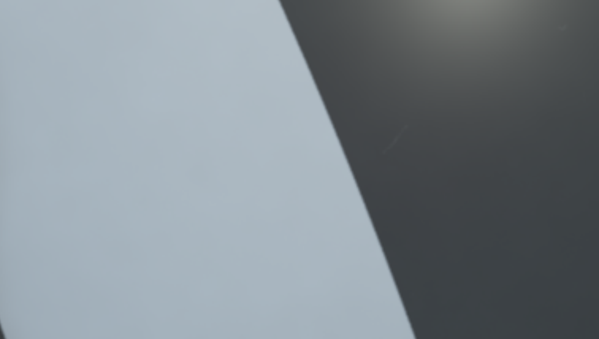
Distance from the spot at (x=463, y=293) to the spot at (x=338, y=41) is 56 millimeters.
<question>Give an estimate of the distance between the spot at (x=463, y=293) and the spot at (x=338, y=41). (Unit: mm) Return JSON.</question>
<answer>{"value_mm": 56}</answer>
